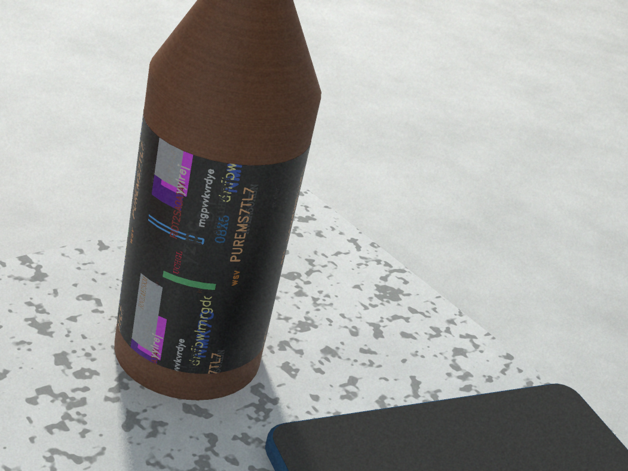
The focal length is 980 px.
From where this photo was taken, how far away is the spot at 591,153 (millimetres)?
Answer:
731 millimetres
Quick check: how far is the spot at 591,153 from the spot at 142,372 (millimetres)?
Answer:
436 millimetres
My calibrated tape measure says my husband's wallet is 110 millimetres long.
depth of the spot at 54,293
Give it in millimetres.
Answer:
460 millimetres
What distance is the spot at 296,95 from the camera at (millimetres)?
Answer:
358 millimetres
